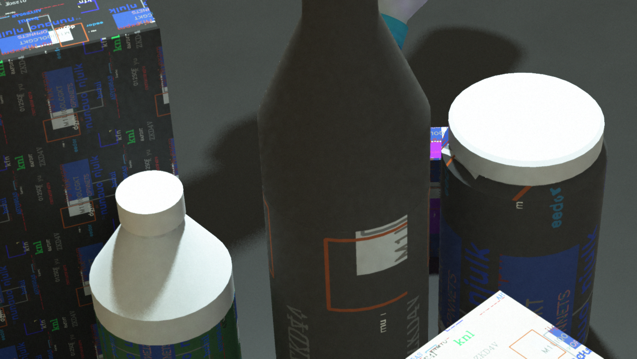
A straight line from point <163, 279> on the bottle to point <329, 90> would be 5 inches long.
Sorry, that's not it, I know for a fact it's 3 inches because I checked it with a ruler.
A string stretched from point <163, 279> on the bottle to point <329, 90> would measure 3 inches.
